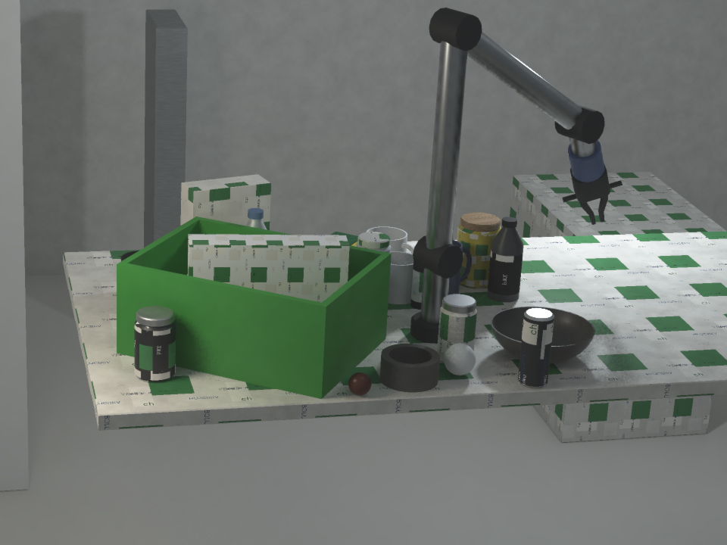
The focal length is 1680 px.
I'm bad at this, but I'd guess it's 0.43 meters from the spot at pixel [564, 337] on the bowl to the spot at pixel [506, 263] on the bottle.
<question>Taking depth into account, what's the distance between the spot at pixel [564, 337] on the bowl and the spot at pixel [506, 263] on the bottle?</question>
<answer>The distance is about 0.24 meters.</answer>
